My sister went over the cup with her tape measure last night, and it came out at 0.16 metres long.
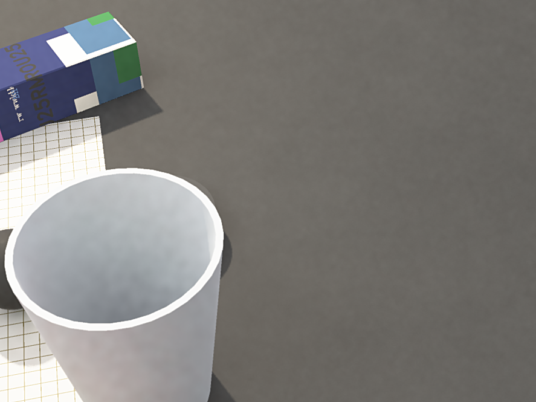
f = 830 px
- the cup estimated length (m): 0.16
